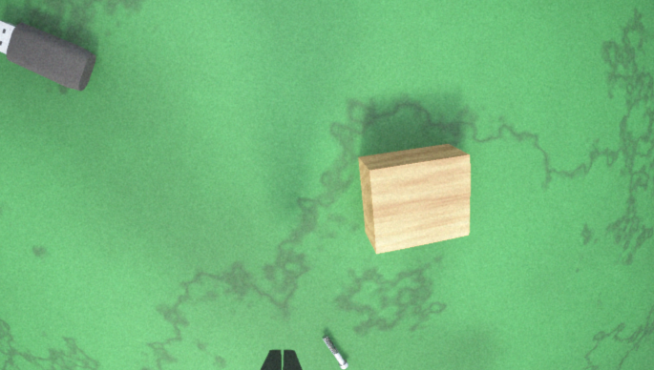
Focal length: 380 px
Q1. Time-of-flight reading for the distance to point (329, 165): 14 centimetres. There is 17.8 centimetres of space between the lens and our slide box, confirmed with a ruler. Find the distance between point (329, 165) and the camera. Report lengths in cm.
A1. 14 centimetres

